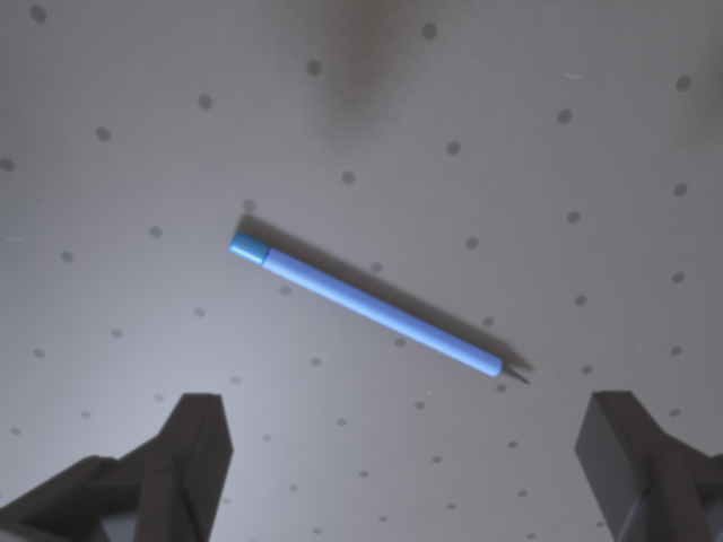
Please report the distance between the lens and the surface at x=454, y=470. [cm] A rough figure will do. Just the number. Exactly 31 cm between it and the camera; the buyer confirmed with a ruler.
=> 31
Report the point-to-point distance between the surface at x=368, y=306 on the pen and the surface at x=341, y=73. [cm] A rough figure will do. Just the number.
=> 11
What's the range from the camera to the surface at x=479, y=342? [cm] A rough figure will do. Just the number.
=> 26
